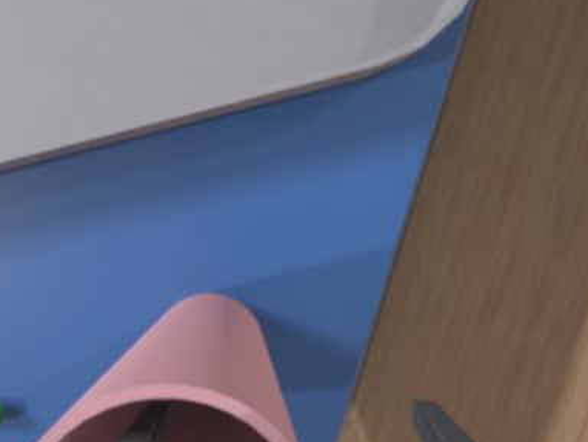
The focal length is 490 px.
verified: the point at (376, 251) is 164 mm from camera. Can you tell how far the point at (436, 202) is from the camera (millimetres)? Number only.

808

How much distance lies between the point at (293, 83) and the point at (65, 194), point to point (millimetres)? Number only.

80

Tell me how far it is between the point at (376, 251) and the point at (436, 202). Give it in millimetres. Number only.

676

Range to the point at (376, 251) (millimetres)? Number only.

164

